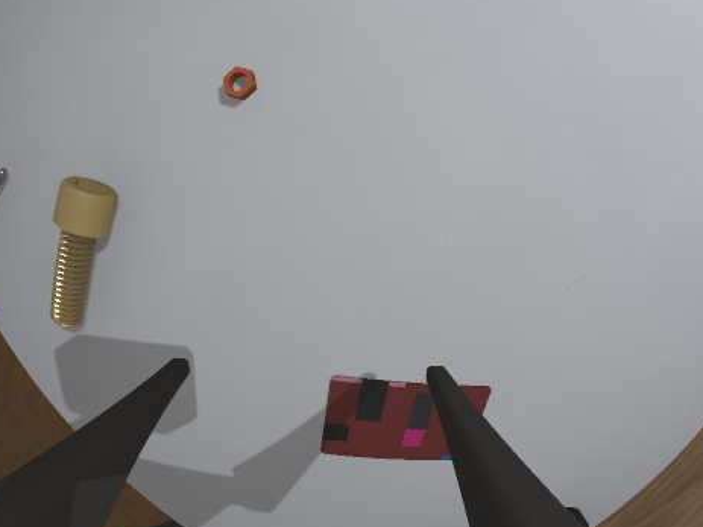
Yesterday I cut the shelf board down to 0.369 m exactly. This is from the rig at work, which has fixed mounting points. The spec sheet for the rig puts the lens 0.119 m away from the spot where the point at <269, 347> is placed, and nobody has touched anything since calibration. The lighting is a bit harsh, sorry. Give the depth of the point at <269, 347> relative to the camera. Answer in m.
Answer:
0.119
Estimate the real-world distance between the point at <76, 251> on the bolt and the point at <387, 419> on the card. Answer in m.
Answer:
0.132
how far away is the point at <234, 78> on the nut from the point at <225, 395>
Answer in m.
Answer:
0.116
